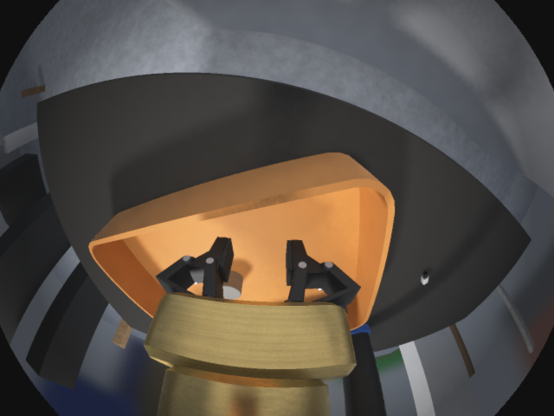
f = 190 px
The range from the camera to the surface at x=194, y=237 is 18.9 cm.
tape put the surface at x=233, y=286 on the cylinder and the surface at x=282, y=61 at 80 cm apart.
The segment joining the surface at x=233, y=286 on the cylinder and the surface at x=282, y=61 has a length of 80 cm.
